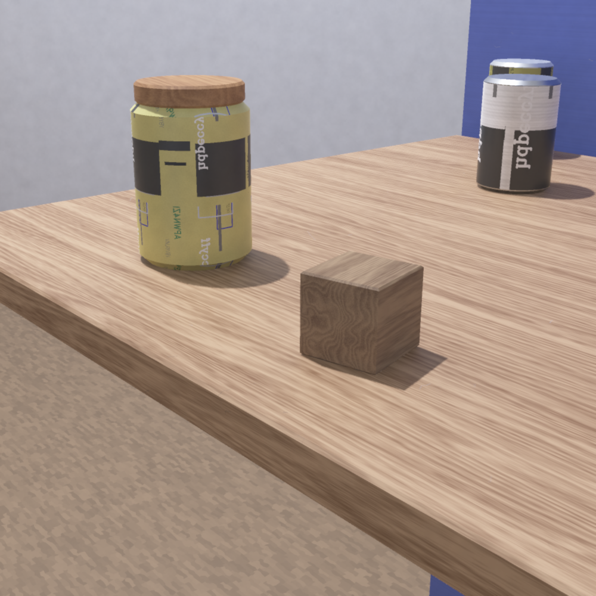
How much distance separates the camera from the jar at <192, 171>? 587 mm
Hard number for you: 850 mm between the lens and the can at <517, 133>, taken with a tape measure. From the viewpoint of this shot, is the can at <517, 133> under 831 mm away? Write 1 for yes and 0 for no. 0
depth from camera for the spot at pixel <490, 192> 883 mm
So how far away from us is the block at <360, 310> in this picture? 459 mm
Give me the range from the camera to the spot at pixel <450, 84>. 3784 mm
